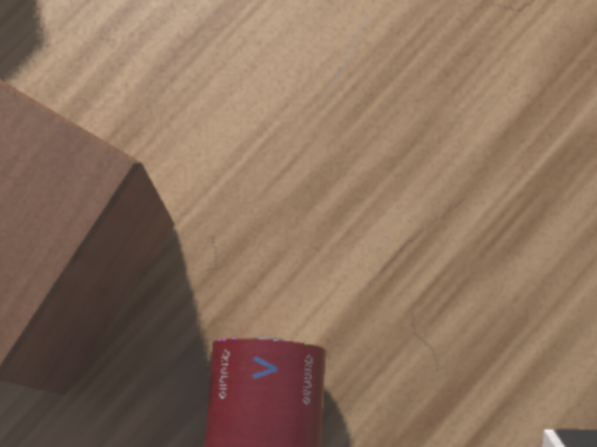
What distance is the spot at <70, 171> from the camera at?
16.8 centimeters
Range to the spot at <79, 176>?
16.8 centimeters
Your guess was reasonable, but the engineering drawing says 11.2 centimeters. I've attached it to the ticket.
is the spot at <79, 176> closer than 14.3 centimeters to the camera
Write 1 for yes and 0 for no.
1
